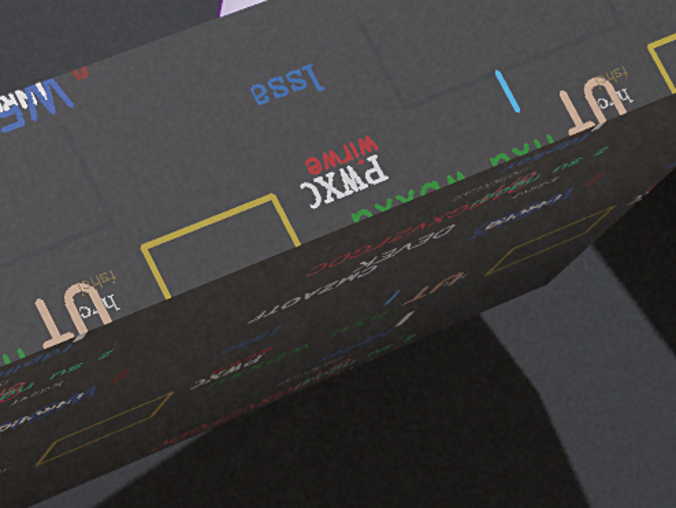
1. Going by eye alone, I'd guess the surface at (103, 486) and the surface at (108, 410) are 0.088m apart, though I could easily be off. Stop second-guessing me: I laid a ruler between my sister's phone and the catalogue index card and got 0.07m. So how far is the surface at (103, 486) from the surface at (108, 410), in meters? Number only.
0.153
